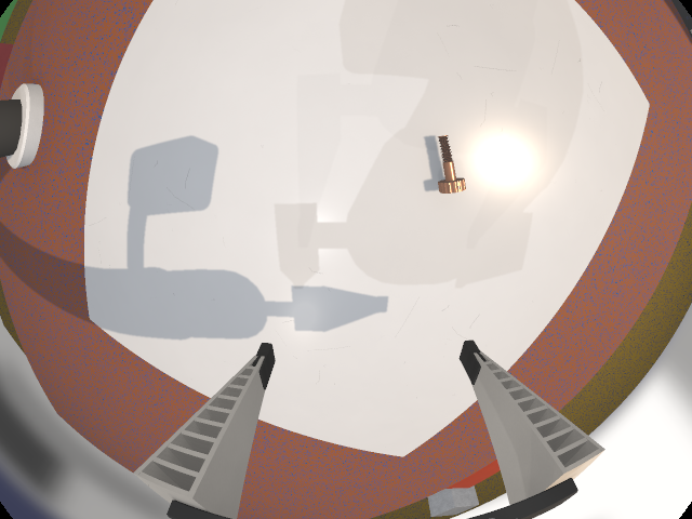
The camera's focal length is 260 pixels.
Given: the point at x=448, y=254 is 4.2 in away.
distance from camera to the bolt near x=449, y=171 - 3.4 in
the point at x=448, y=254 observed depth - 4.2 in
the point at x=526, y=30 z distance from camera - 2.6 in
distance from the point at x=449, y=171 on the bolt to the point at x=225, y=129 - 3.4 in
